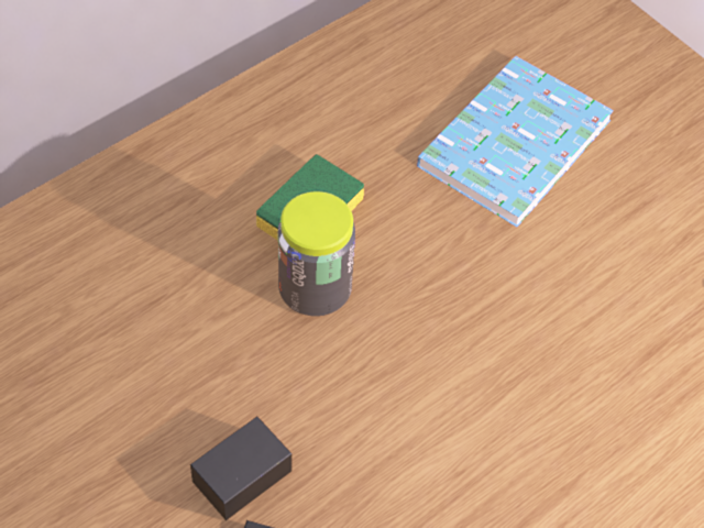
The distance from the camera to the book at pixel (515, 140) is 1.54 metres.
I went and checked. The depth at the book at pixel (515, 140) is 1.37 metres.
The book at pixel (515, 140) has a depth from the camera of 1.37 metres.
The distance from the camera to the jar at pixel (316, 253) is 1.18 metres.
